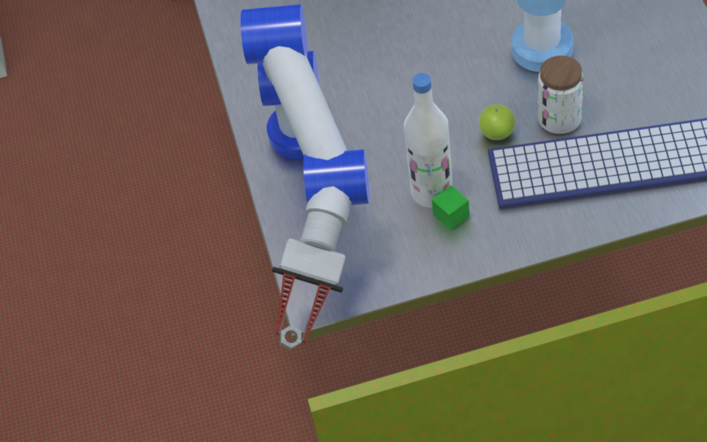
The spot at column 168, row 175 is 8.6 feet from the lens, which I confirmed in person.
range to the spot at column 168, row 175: 8.6 feet
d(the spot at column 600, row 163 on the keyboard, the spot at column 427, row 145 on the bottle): 0.8 feet
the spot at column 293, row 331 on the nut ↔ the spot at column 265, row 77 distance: 1.2 feet
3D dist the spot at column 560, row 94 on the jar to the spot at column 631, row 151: 0.4 feet
